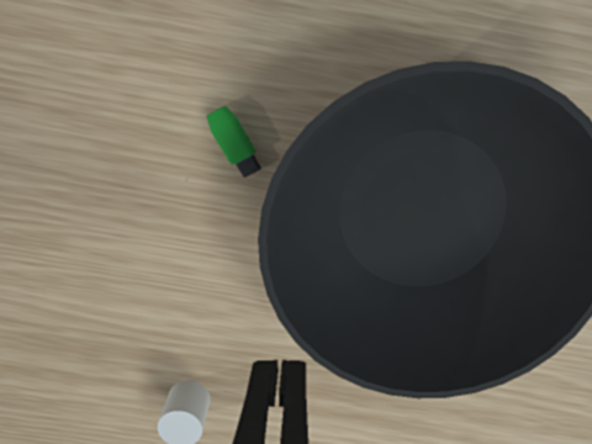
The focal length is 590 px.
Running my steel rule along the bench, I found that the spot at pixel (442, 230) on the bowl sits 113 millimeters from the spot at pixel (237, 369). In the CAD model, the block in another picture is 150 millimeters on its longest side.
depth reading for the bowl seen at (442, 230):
238 millimeters.
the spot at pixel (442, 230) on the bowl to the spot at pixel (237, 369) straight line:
113 millimeters.
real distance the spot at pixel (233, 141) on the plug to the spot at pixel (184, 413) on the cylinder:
120 millimeters.
